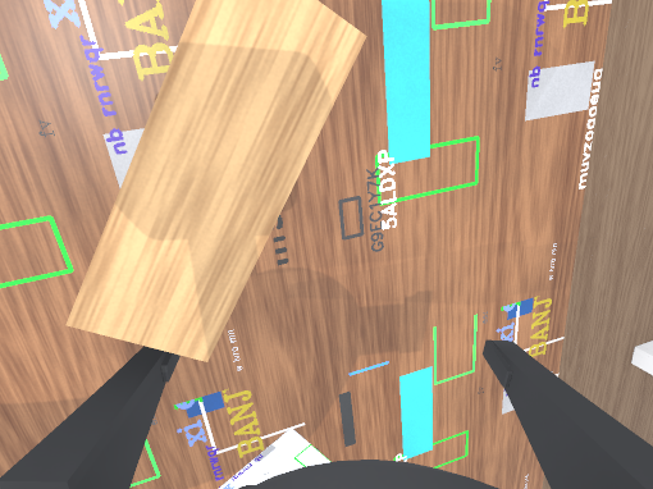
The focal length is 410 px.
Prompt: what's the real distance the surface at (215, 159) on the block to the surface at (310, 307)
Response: 0.09 metres

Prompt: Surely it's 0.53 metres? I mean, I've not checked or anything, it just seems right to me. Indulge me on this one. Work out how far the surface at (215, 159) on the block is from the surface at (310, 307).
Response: 0.09 metres

